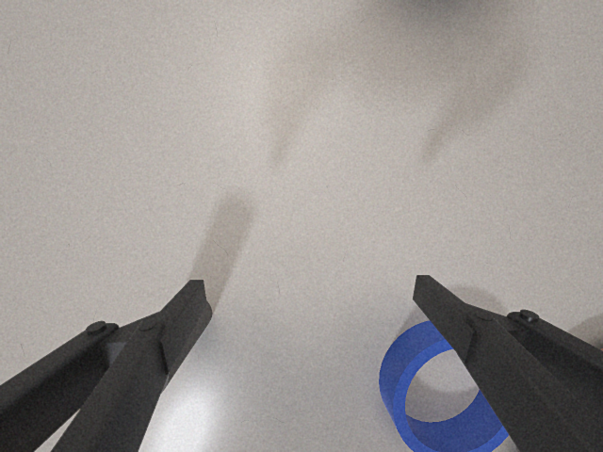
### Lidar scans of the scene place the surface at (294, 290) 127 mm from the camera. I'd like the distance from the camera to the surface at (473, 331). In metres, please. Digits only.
0.054

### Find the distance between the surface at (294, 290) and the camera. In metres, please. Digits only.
0.127

